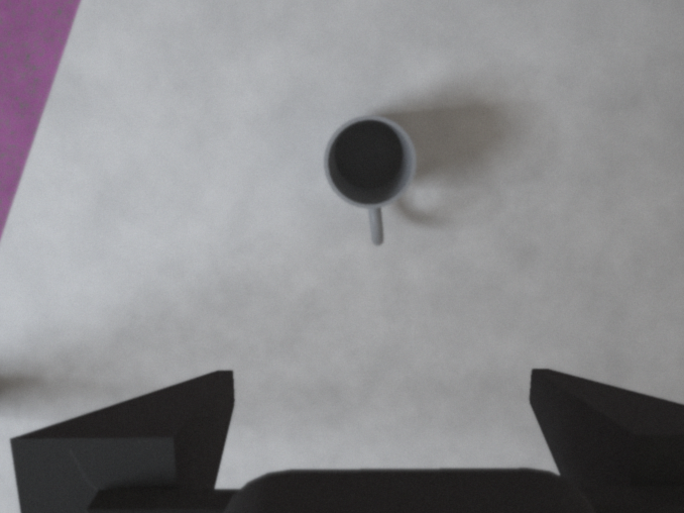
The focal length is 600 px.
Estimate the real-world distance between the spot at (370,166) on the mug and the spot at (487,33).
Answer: 14.7 centimetres.
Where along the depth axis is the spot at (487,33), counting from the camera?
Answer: 50.1 centimetres.
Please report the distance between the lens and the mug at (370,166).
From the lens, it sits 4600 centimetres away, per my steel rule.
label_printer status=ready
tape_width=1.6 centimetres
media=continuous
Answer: Roughly 52.5 centimetres. The 4600 centimetres figure must have the wrong number or unit.
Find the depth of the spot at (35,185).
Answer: 54.3 centimetres.
